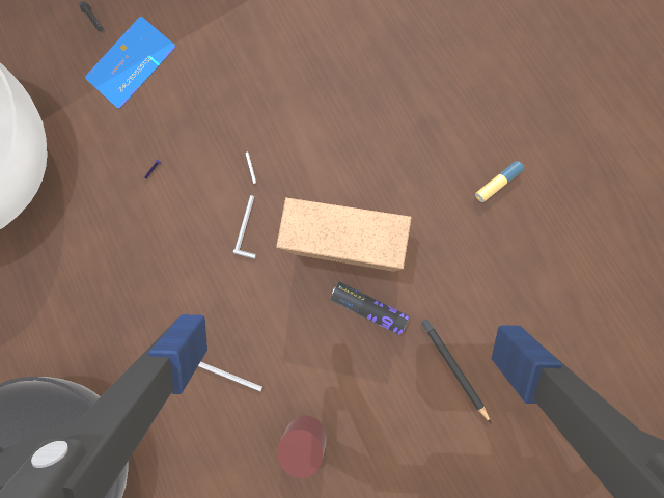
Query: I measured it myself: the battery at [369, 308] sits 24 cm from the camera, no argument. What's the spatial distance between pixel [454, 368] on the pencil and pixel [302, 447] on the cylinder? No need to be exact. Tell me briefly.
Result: Straight line: 12 cm.
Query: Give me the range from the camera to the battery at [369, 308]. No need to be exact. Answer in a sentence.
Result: It's 24 cm away.
